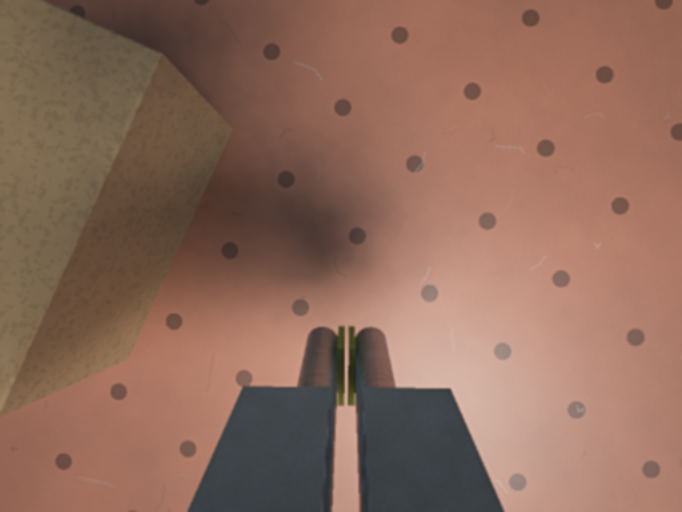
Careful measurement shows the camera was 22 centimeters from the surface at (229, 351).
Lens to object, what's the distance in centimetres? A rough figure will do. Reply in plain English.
The surface at (229, 351) is at a depth of 22 centimeters.
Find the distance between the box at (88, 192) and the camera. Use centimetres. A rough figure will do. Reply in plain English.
The camera sees the box at (88, 192) at a depth of 14 centimeters.
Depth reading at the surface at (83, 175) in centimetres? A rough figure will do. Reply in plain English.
The z-distance from the camera to the surface at (83, 175) is 14 centimeters.
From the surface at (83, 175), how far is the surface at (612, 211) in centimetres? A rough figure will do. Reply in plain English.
As the crow flies, the surface at (83, 175) to the surface at (612, 211) is 26 centimeters.
